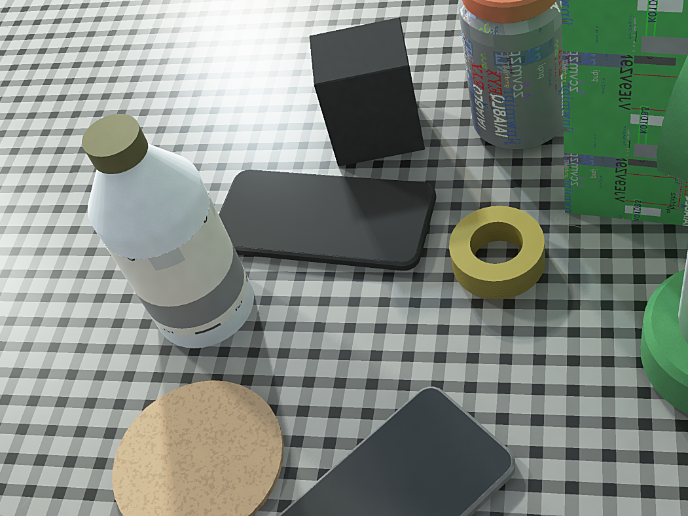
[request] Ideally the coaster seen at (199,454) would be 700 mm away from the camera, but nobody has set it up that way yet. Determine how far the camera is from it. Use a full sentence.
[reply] The coaster seen at (199,454) has a depth from the camera of 537 mm.
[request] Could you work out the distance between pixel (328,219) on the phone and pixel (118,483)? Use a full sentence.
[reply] As the crow flies, pixel (328,219) on the phone to pixel (118,483) is 208 mm.
